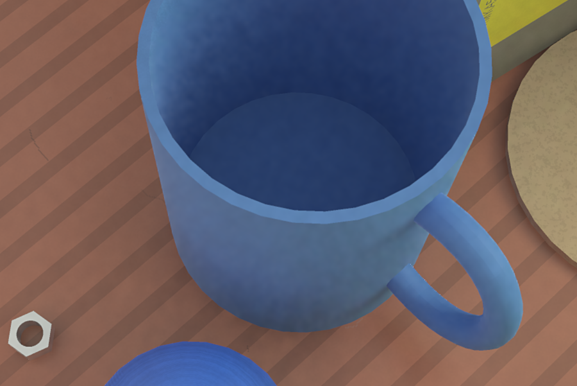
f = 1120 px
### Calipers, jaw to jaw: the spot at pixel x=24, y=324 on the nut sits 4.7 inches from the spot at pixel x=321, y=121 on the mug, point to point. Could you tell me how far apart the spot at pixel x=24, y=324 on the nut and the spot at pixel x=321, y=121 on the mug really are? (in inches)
4.7

